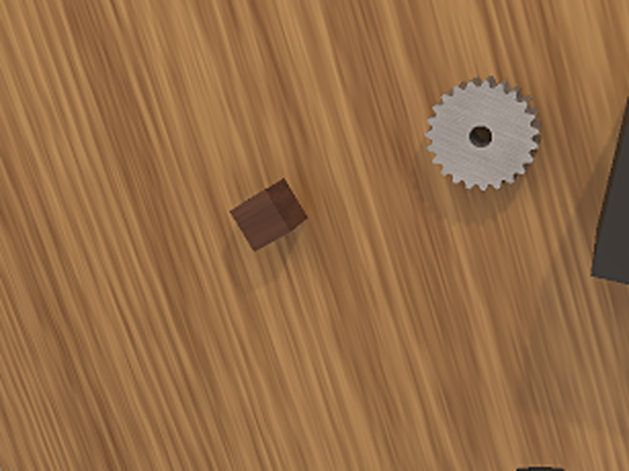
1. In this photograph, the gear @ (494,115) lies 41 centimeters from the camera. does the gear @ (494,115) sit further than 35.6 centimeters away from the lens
yep
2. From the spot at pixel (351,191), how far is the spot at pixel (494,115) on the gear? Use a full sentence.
Measured point to point, the spot at pixel (494,115) on the gear and the spot at pixel (351,191) are 10 centimeters apart.
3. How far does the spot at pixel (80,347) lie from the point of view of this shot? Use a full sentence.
The distance from the camera to the spot at pixel (80,347) is 58.5 centimeters.
